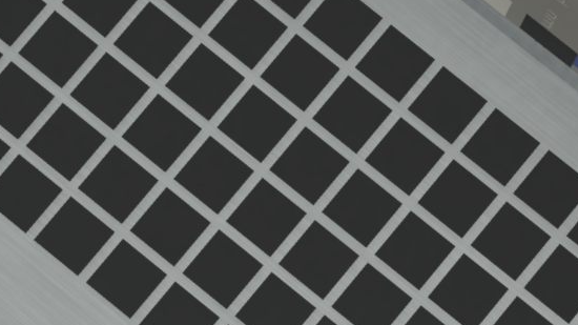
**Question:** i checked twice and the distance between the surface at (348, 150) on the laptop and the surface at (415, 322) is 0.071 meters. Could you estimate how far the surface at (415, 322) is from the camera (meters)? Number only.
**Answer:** 1.294

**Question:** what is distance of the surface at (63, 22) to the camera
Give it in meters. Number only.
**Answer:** 1.319

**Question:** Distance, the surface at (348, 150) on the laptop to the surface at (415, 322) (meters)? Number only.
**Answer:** 0.071

